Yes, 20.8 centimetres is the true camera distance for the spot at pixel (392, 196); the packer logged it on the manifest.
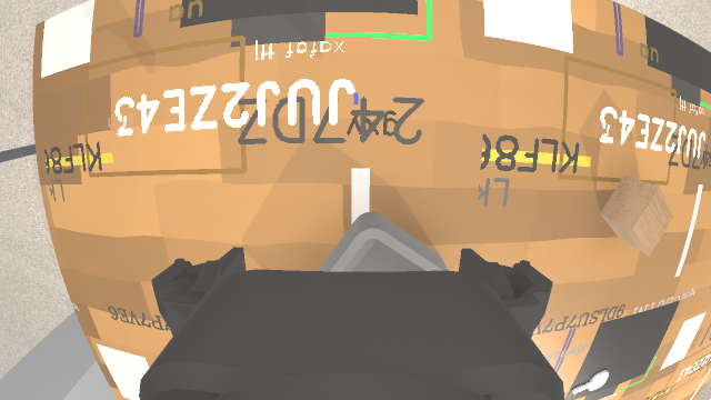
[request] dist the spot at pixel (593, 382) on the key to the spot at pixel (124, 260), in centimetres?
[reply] 49.9 centimetres
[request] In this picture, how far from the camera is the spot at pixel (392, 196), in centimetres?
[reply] 20.8 centimetres
